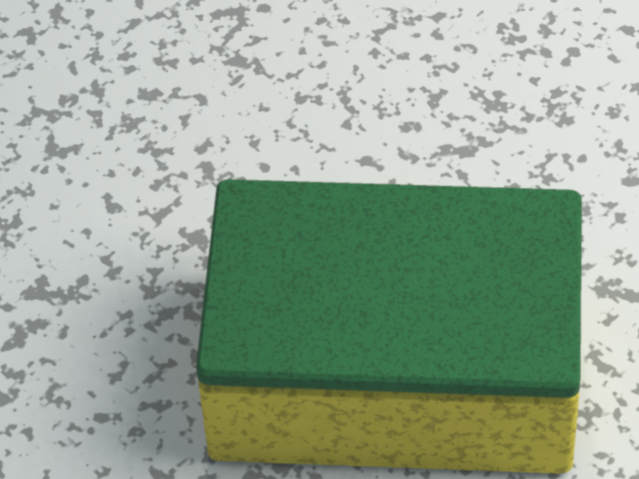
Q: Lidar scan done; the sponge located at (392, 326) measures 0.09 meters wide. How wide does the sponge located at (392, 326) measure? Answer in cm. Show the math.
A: Real span ≈ 9.0 cm (given)
Answer: 9.0 cm
